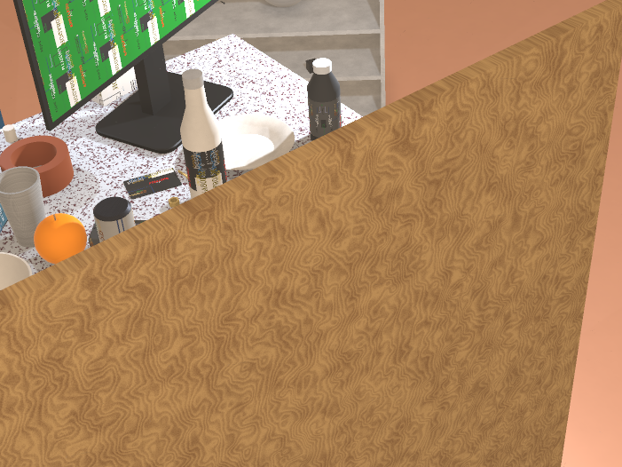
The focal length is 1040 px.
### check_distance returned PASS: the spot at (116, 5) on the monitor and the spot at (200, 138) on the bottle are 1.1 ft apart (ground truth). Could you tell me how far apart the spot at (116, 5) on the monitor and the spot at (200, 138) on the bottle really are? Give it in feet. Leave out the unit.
1.1

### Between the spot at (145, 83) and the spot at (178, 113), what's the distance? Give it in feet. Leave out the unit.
0.3

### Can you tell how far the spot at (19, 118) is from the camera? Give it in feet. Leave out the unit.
13.5

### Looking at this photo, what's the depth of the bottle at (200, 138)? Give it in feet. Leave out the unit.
5.9

